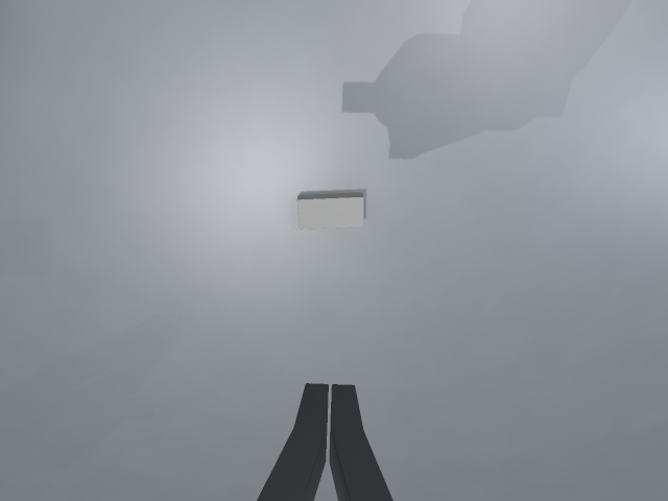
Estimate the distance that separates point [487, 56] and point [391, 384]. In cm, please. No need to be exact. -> 32
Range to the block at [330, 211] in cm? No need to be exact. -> 30
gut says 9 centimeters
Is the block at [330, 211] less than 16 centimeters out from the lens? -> No
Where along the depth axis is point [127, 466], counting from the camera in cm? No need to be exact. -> 45
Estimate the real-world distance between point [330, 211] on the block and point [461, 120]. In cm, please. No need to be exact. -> 12
